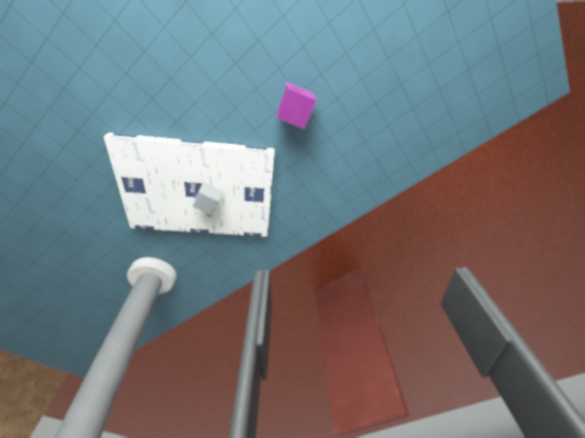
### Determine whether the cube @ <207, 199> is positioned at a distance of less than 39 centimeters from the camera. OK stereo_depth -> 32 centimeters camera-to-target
Yes.

